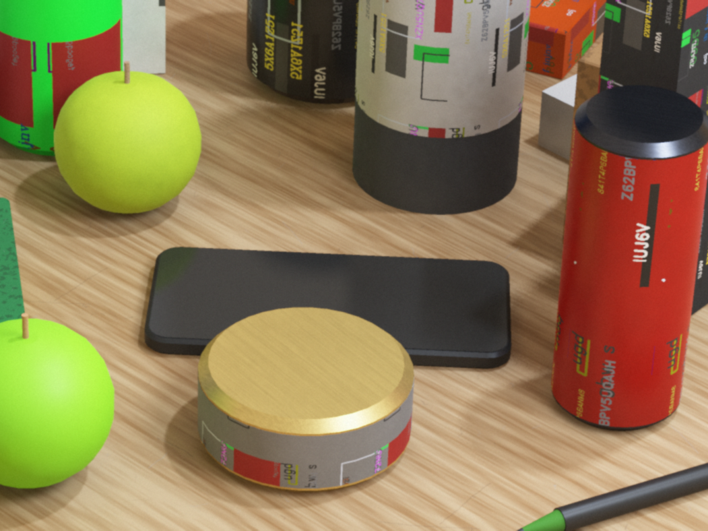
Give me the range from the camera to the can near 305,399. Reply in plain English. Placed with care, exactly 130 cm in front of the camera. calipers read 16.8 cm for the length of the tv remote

In camera coordinates, the can near 305,399 has a depth of 130 cm.

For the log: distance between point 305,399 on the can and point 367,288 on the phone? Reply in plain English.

Point 305,399 on the can and point 367,288 on the phone are 15 cm apart.

